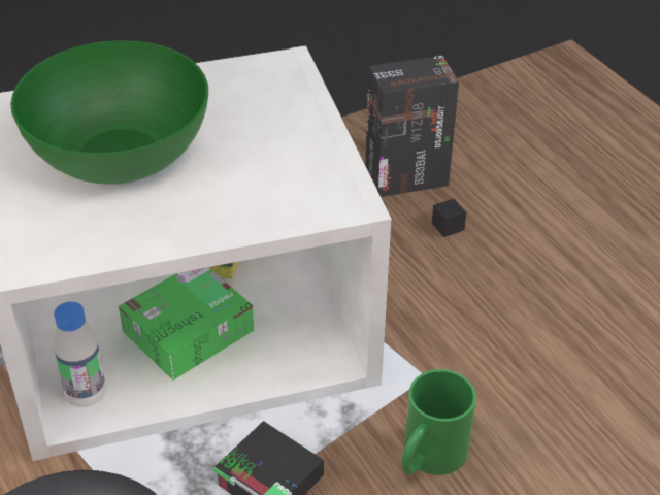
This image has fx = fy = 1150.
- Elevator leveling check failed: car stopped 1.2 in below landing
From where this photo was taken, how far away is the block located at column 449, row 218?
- 56.9 in
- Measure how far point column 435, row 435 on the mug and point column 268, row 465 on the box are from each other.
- 6.7 in
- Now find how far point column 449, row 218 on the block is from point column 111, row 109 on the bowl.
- 17.9 in
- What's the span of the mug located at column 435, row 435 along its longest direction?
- 4.3 in
